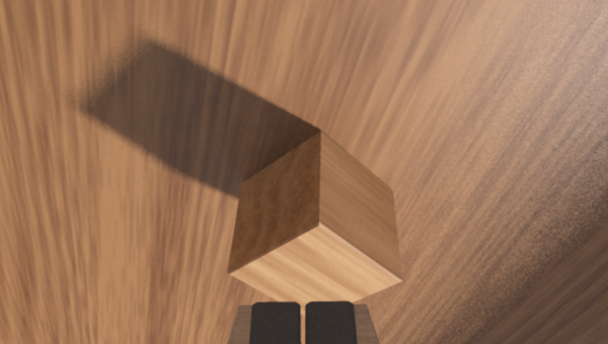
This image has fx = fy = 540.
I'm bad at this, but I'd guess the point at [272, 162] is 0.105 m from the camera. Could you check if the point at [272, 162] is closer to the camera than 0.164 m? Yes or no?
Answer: no
